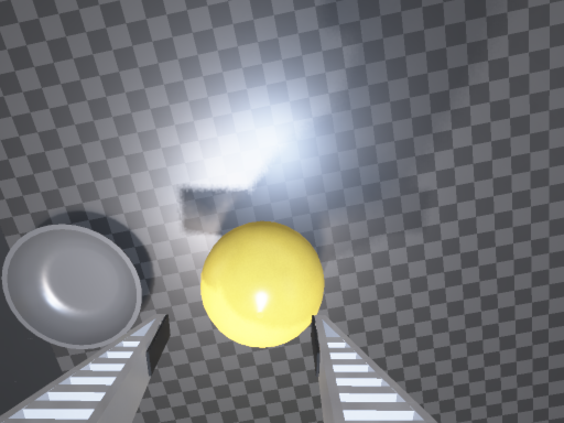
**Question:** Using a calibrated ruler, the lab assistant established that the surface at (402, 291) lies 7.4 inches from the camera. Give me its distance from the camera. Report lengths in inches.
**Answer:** 7.4 inches.

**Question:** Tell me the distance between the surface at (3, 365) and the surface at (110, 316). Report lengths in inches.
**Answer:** About 47.7 inches.

